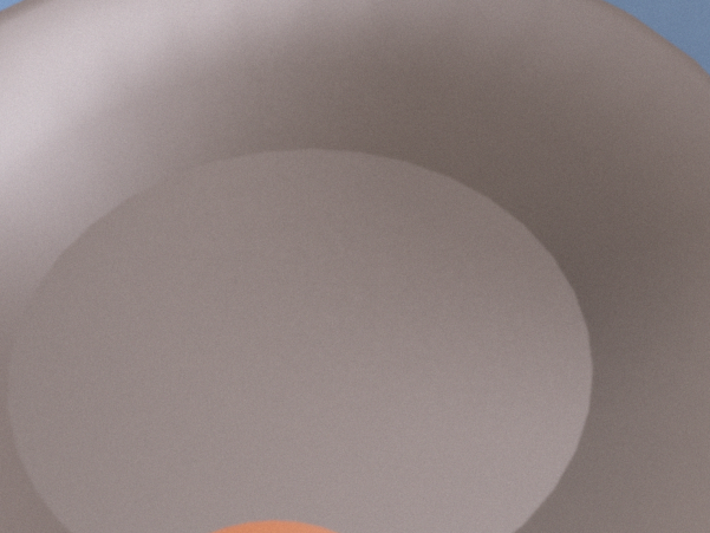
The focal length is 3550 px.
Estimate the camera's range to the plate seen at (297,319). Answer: Maybe 51.3 cm.
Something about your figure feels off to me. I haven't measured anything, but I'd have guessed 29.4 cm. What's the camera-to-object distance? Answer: Somewhere near 51.3 cm.
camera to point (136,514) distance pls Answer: 49.2 cm or so.
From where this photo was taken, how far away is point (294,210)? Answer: That's 52.6 cm.
